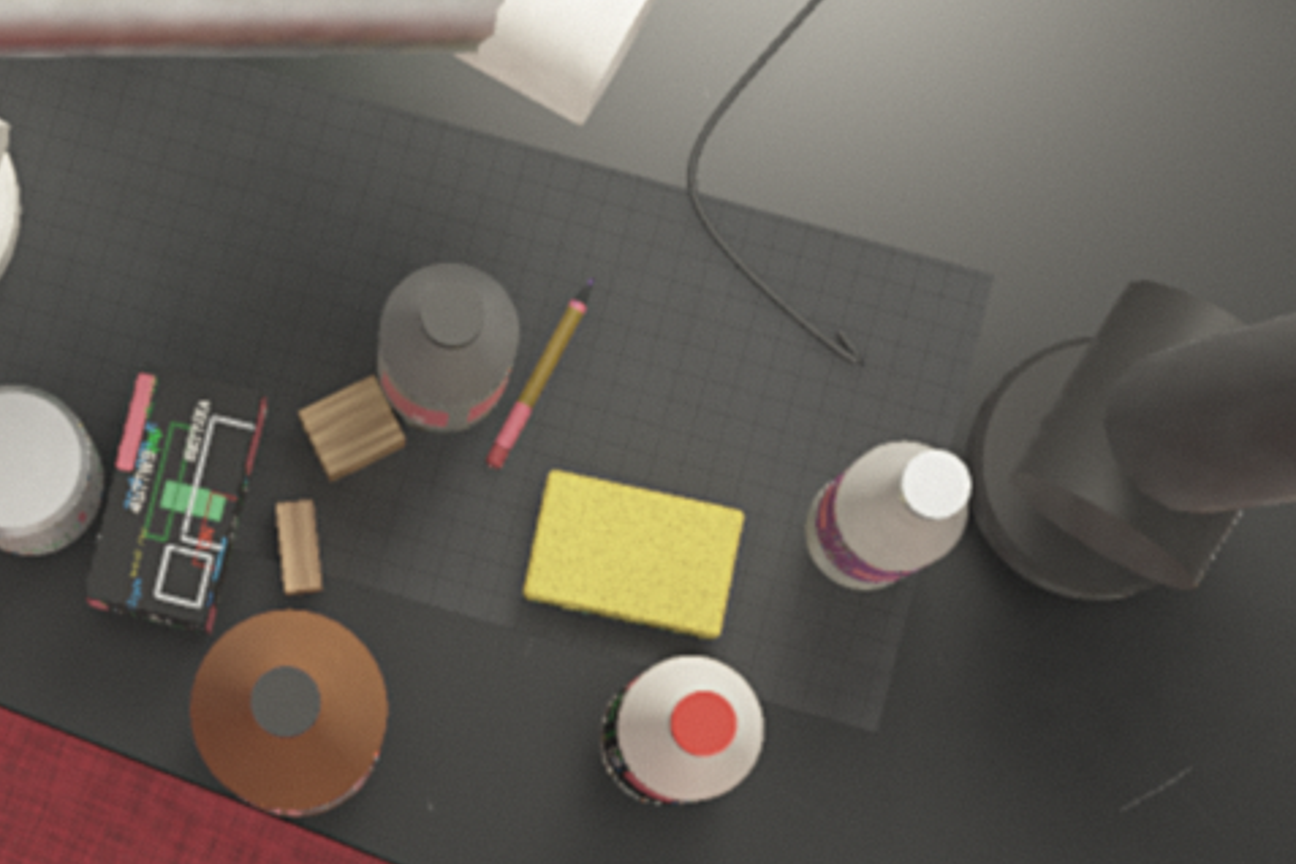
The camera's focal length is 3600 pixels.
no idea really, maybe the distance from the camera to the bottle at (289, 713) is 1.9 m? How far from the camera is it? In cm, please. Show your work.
Physical span ≈ 8.5 cm
Endpoints: (191, 713), (384, 713)
Span in pixels = 384 − 191 = 193 px
Depth = focal length × physical span ÷ span in pixels = 3600 × 8.5 ÷ 193 = 158.5 cm
